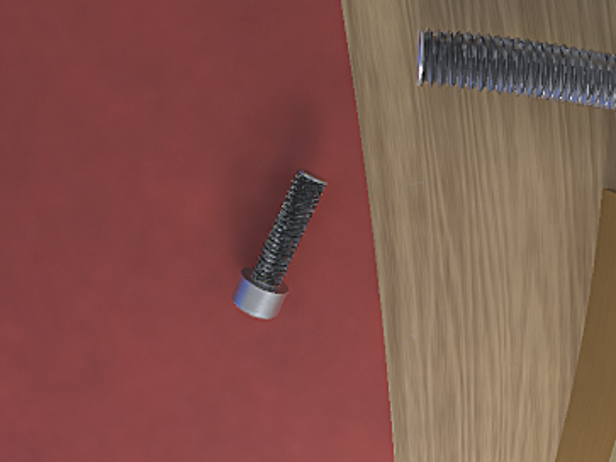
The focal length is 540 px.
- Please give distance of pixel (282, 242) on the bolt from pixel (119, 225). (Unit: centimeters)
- 7.1cm
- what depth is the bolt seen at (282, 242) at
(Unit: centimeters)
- 18.5cm
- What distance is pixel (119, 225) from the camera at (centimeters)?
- 20.7cm
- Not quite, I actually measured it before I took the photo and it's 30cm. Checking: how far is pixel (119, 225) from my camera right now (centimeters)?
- 30cm
